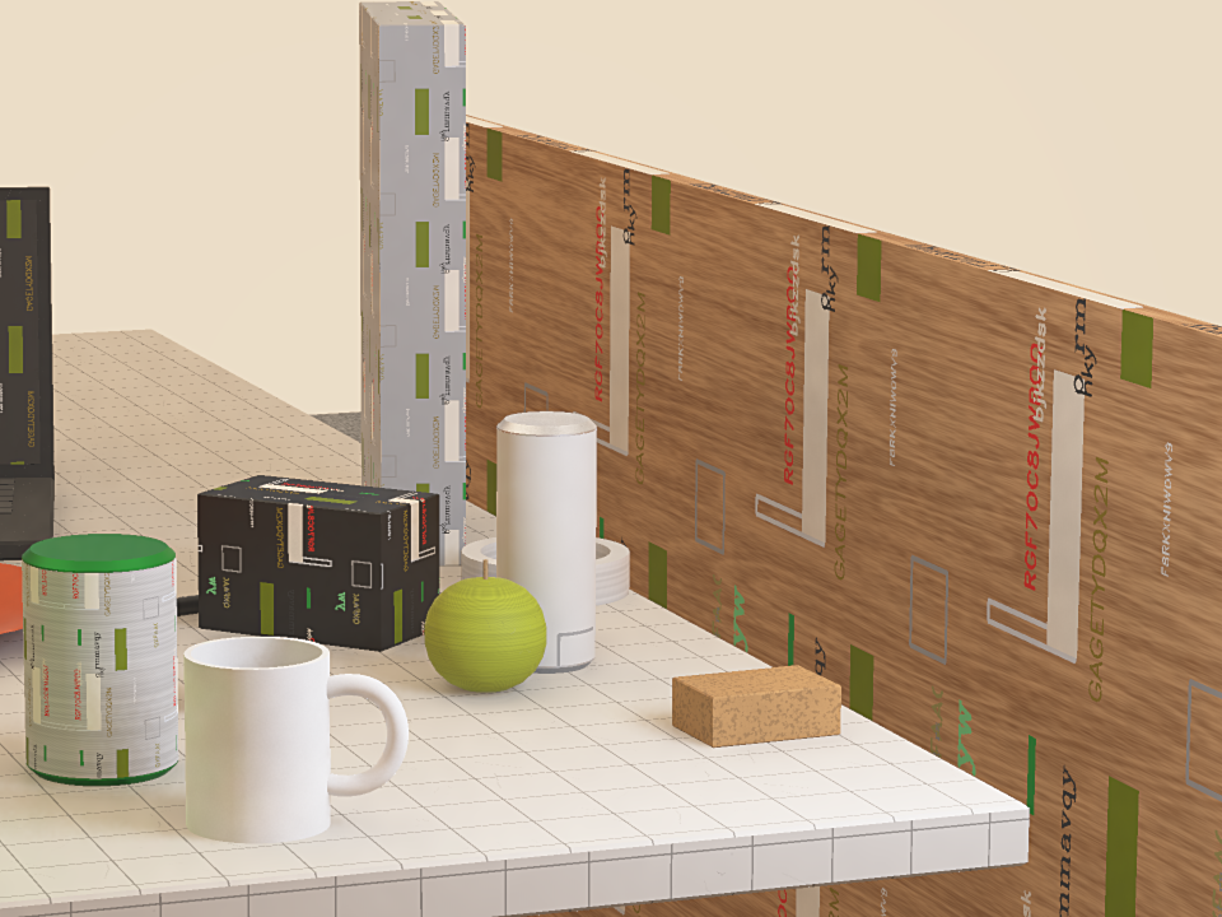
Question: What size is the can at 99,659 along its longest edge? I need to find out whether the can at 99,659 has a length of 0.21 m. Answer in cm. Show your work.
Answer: Depth ≈ 196.7 cm
Edges: (98, 534), (101, 784)
Apparent size = √((101 - 98)² + (784 - 534)²) = 250 px
Focal length ≈ 4100 px
True size = depth · apparent size / focal length = 196.7 · 250 / 4100 = 12.0 cm
